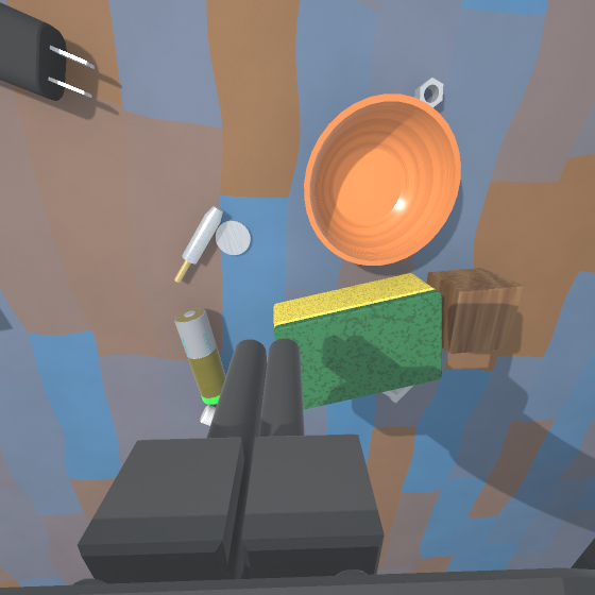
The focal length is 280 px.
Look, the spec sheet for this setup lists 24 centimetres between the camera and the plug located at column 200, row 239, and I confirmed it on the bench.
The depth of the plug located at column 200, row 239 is 24 centimetres.
